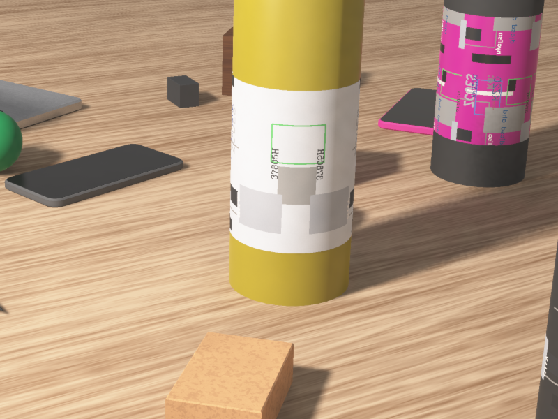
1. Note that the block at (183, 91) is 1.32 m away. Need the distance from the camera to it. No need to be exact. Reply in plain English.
Using the given value, 1.32 m.
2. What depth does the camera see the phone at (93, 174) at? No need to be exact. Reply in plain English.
That's 1.08 m.
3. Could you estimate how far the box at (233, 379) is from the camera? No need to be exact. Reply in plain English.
0.69 m from the camera.
